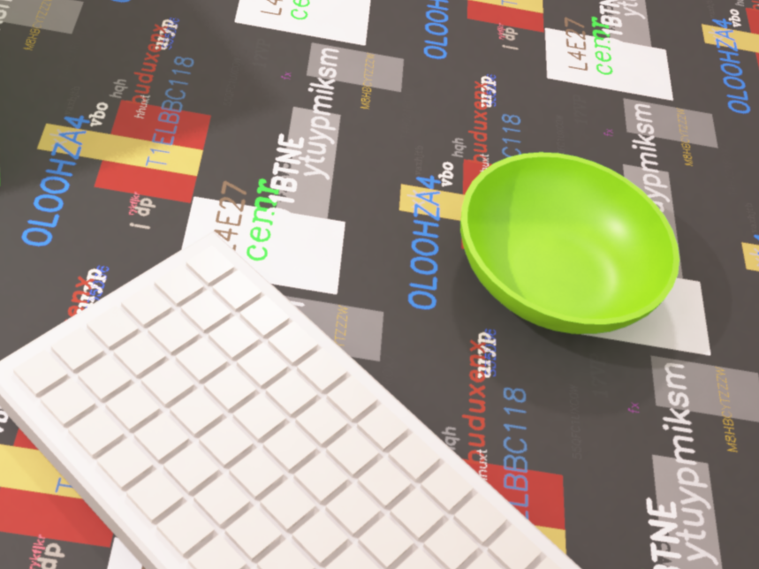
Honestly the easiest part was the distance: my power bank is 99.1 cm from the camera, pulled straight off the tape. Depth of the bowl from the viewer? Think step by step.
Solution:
Physical span ~ 10.9 cm
Endpoints: (462, 209), (675, 280)
Span in the image = sqrt((675 - 462)**2 + (280 - 209)**2) = 225 px
Focal length ~ 1280 px
Distance from the camera = focal length * physical span / span in the image = 1280 * 10.9 / 225 = 62.0 cm
